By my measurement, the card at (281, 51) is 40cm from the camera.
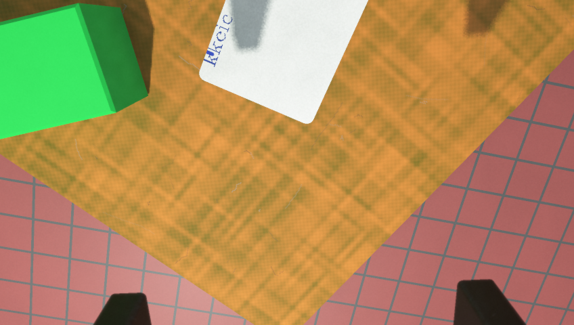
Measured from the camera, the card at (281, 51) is 40cm away.
